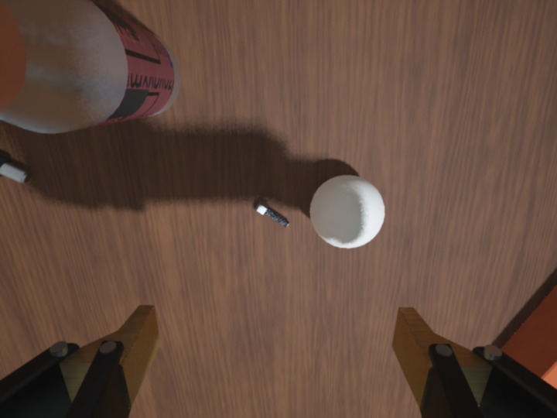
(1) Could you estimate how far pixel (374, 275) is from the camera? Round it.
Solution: about 9 inches
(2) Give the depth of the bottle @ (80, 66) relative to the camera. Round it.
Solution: about 4 inches
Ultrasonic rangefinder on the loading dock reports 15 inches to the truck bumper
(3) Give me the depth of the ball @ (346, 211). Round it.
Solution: about 7 inches
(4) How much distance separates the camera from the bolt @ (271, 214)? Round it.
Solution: about 8 inches
